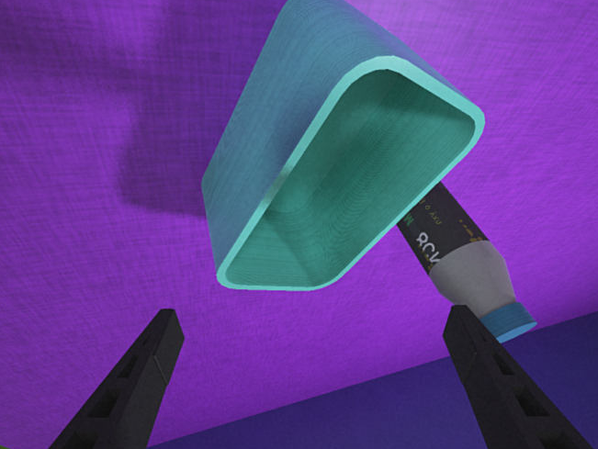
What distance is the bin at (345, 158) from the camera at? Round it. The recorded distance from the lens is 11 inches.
It's 11 inches away.
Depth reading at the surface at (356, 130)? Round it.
11 inches from the camera.
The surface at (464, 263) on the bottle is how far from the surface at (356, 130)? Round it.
I get 5 inches.
